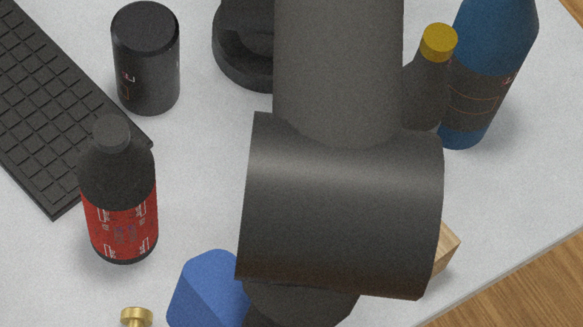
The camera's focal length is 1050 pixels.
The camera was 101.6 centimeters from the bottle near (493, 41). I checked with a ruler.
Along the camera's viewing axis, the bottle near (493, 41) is 101.6 centimeters out.
